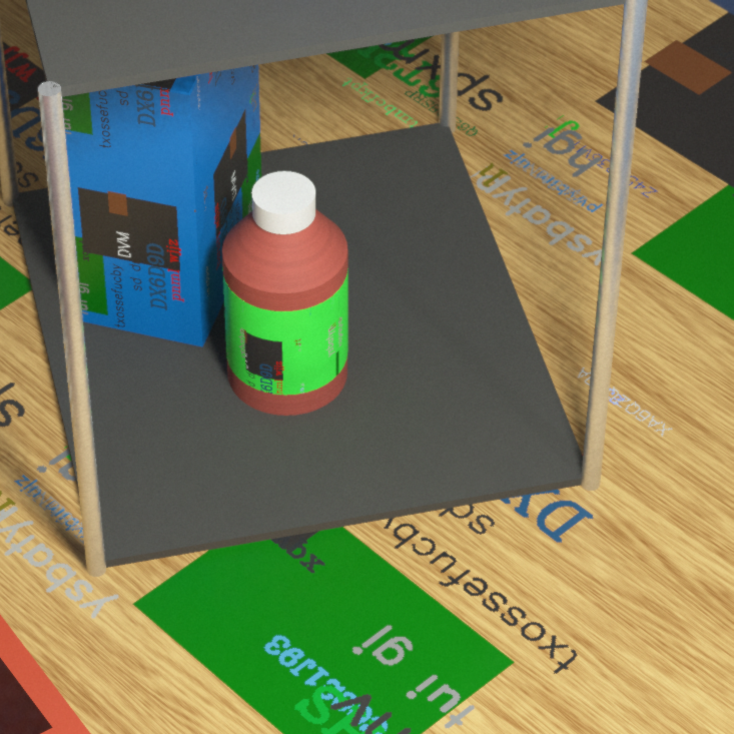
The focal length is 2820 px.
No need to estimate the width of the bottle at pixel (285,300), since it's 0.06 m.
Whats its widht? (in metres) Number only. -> 0.06
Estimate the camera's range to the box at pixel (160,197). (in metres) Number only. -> 1.4
